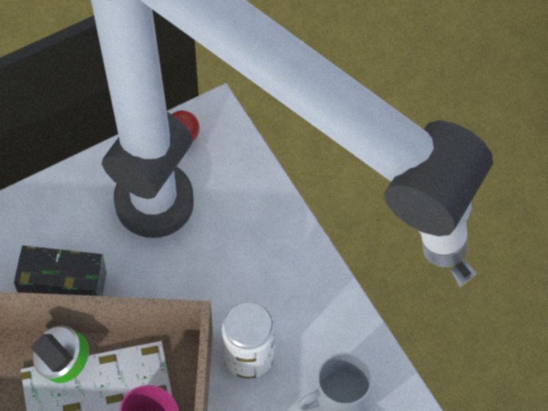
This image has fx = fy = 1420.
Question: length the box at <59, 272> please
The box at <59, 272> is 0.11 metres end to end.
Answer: 0.11 metres

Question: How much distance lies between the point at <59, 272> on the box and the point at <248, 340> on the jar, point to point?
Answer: 0.27 metres

